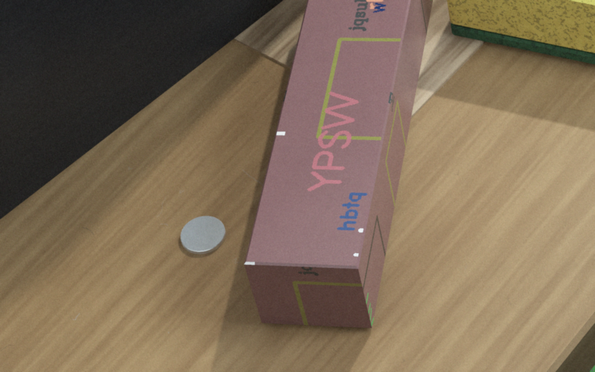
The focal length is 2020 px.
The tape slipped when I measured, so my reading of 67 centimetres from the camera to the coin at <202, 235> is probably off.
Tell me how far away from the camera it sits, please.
82 centimetres
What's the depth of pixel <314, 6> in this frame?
84 centimetres
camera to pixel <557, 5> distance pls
83 centimetres
